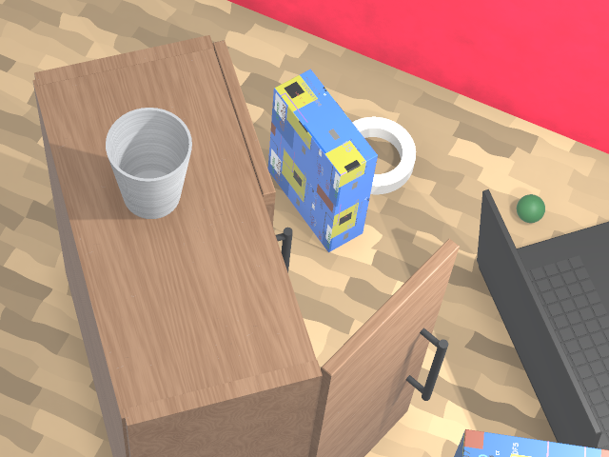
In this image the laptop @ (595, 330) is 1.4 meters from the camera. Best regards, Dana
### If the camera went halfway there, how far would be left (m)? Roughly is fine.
0.7 meters

